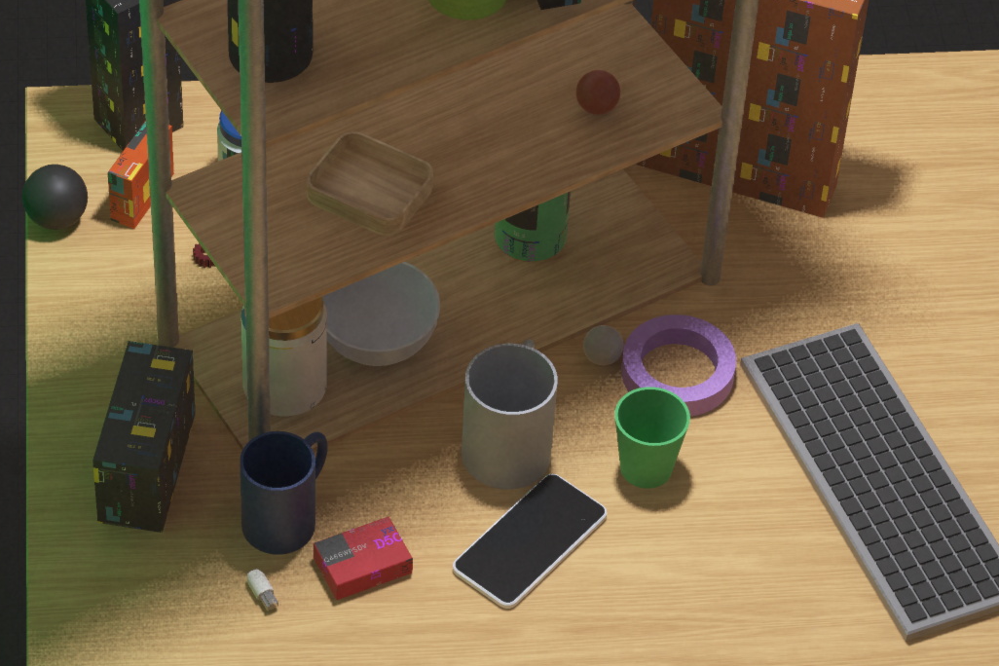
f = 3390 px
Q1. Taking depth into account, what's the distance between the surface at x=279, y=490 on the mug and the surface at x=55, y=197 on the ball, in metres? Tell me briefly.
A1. approx 0.47 m

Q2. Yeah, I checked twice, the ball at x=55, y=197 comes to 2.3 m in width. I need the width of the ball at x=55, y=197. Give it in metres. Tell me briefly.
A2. It looks closer to 0.06 m, so I'd double-check that 2.3 m.

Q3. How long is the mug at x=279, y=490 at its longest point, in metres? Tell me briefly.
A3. 0.12 m or so.

